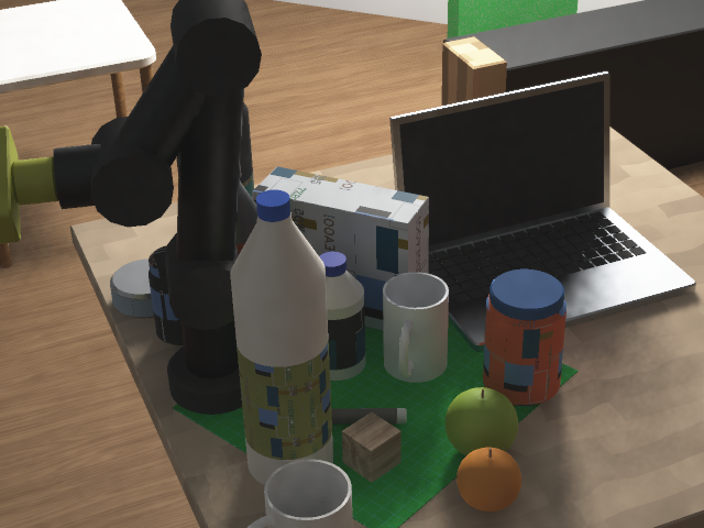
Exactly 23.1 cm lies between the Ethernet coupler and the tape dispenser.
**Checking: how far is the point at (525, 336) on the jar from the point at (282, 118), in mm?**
2314 millimetres

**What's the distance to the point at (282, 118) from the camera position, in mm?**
3538 millimetres

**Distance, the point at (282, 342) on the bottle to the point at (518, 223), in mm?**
565 millimetres

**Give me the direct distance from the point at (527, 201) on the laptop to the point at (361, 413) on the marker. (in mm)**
436 millimetres

